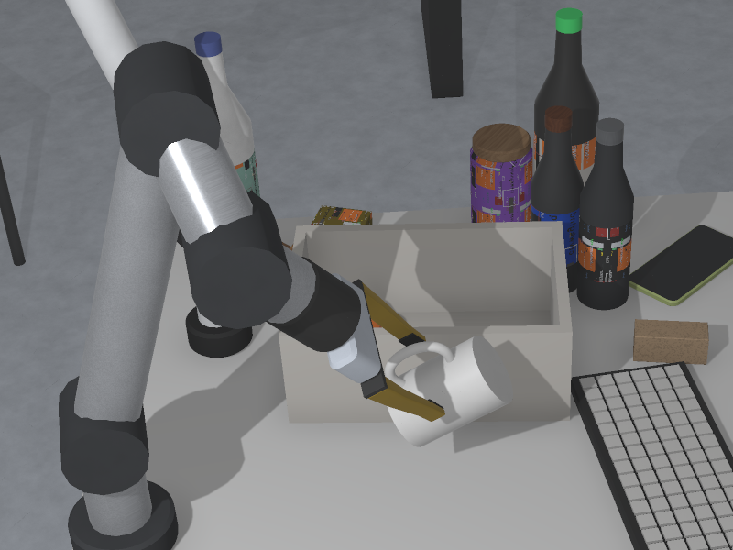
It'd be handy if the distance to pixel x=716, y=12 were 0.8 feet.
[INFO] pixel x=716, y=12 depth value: 14.3 feet
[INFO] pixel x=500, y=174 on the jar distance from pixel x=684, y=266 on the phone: 0.8 feet
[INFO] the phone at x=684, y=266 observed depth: 5.8 feet
